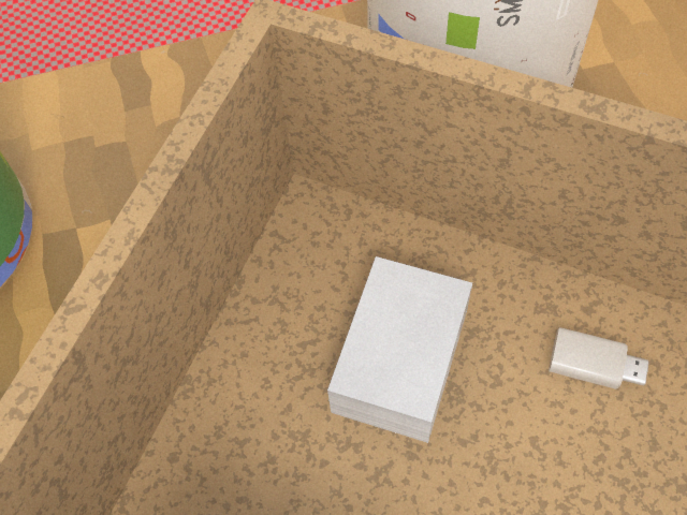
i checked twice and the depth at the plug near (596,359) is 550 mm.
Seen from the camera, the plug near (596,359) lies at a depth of 550 mm.
